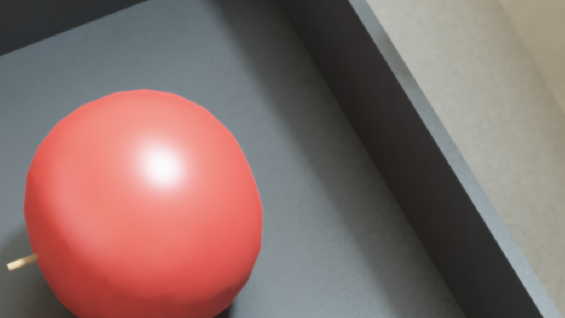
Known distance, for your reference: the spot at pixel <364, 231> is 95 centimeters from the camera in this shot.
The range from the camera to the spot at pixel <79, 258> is 88 centimeters.
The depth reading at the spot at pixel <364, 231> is 95 centimeters.
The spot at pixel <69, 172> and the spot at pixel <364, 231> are 11 centimeters apart.
